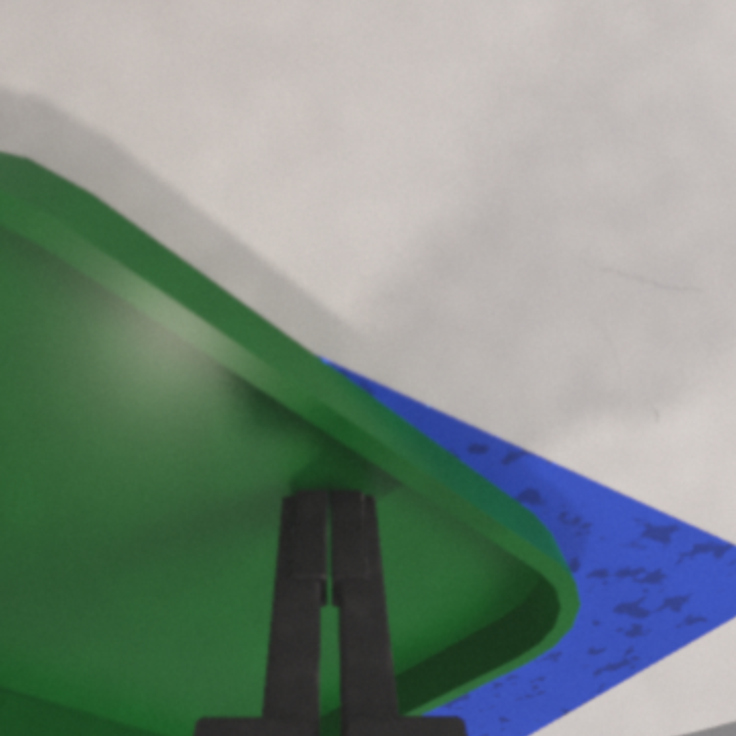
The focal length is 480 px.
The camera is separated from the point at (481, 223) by 10.1 cm.
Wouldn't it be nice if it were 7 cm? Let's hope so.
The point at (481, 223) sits 10.1 cm from the camera.
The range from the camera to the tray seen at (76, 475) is 12.2 cm.
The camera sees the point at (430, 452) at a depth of 12.3 cm.
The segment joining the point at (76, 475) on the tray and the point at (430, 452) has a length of 9.4 cm.
